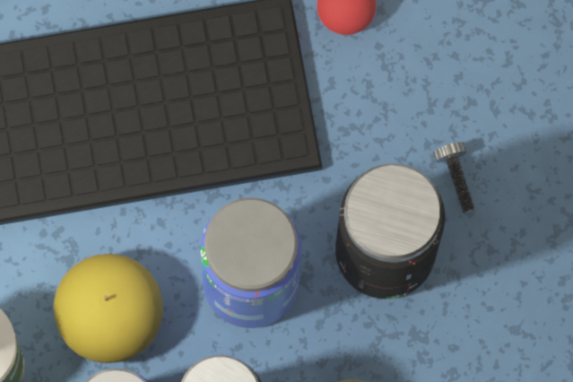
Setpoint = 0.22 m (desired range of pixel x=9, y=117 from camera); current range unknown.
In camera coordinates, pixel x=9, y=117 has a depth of 2.54 m.
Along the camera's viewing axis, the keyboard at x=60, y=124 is 2.54 m out.
